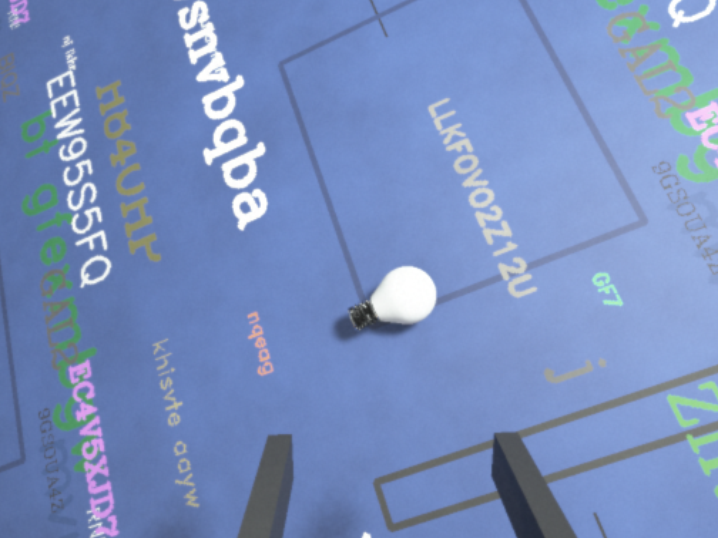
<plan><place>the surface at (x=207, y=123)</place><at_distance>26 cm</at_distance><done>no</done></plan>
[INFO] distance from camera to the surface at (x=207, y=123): 33 cm
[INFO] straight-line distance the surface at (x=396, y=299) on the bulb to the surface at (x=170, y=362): 15 cm
